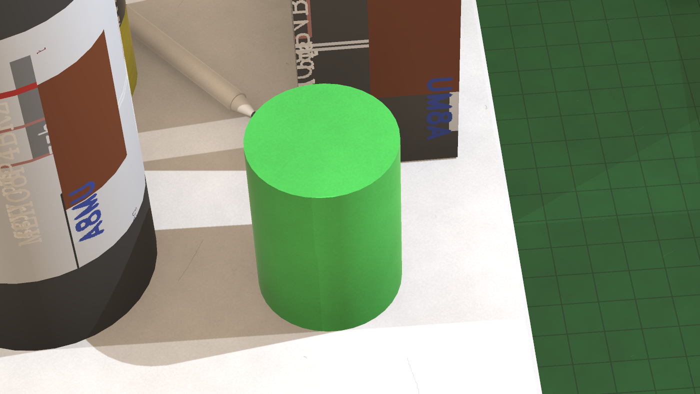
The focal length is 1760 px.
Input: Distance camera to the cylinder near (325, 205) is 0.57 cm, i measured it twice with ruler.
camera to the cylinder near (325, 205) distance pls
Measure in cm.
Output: It looks closer to 60.1 cm, so I'd double-check that 0.57 cm.
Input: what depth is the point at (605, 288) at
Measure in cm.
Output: Approximately 163.8 cm
